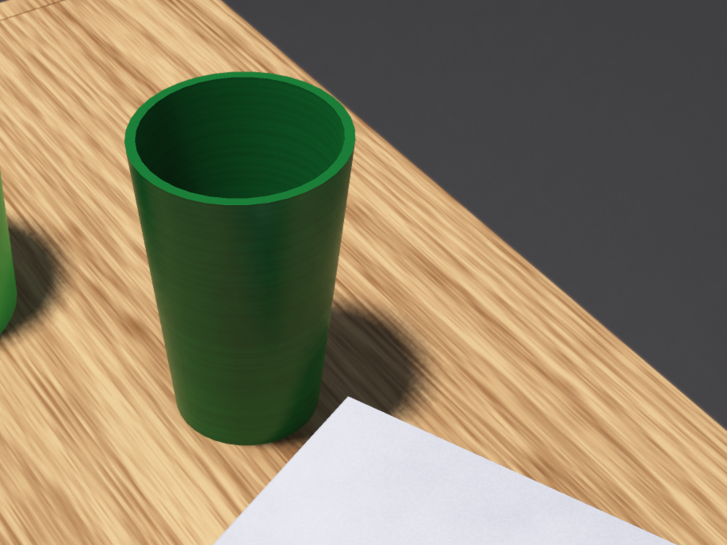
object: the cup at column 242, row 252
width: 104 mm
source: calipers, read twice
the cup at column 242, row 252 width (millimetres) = 104
